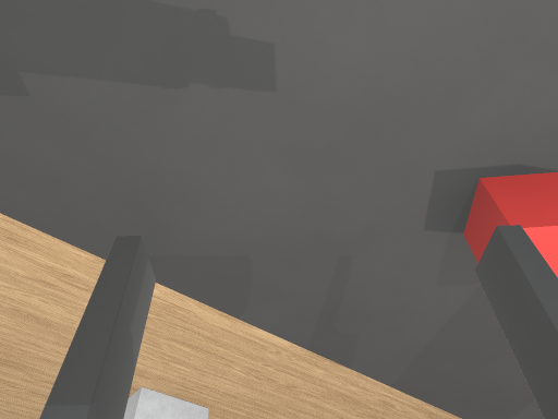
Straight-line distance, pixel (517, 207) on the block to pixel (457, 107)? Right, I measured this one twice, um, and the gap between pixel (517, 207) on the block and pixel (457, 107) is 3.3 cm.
3.3 cm

